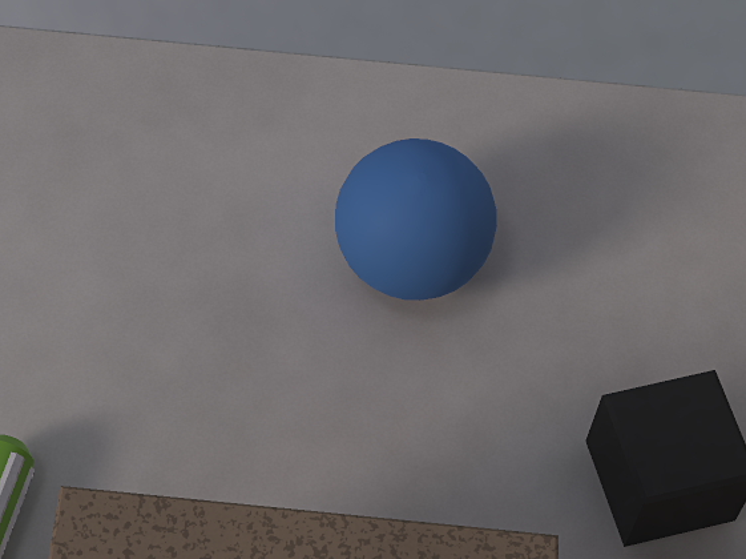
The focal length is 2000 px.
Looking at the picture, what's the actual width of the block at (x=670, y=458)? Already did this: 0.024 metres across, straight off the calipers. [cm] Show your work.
Physical size = 2.4 cm, as given
Answer: 2.4 cm
